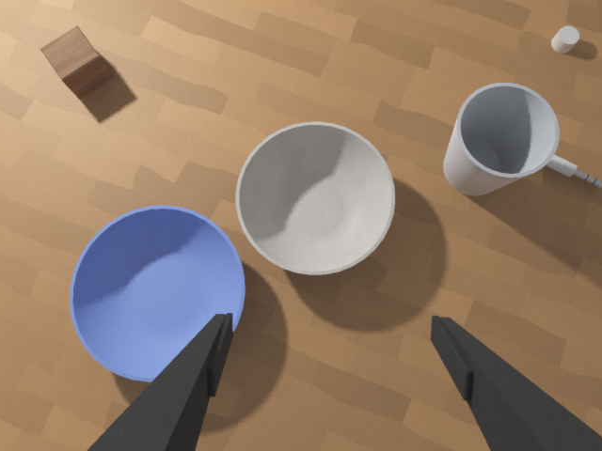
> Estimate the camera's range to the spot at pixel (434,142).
I'd estimate 51.5 centimetres.
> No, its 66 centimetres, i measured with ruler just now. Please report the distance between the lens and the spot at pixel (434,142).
It's 66 centimetres, as stated.
